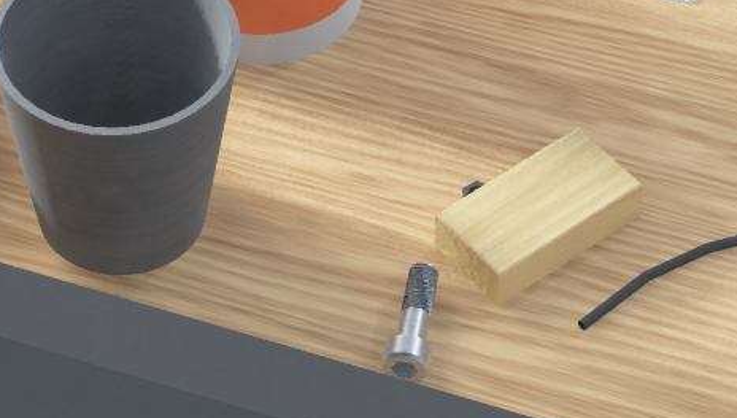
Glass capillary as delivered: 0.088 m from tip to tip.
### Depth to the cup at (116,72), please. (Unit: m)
1.5

